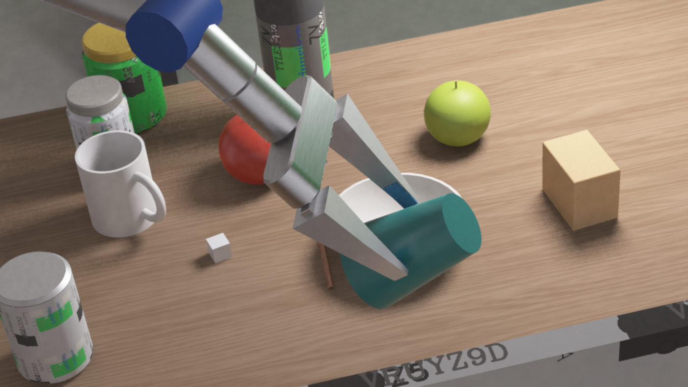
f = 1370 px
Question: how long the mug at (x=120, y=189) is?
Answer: Around 11.4 cm, longest side.

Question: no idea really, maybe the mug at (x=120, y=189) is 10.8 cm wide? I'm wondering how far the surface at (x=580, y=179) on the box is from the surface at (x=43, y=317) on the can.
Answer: My estimate is 54 cm.

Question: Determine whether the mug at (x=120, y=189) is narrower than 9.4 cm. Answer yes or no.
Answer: yes

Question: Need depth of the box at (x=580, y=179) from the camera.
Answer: It's 137.3 cm away.

